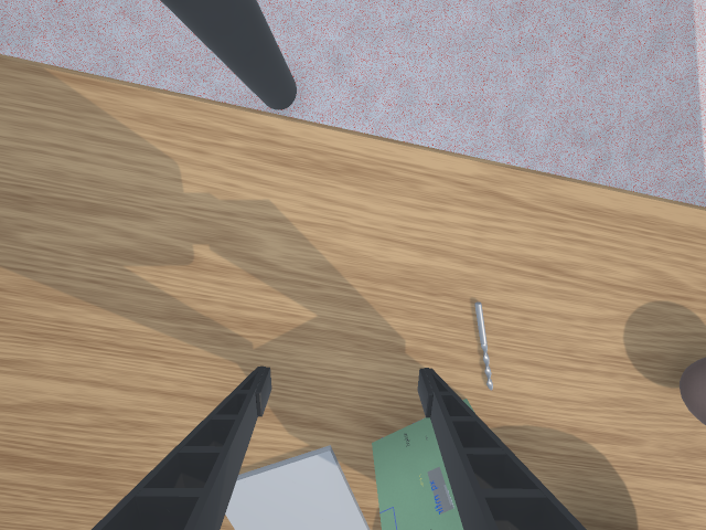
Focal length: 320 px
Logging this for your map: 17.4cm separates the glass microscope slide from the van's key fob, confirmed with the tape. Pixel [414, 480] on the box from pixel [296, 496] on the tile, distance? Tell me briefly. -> I get 8.5cm.
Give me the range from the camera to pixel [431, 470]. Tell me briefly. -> The camera is 15.7cm from pixel [431, 470].
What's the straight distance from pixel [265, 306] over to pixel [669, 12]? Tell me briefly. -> About 113.9cm apart.
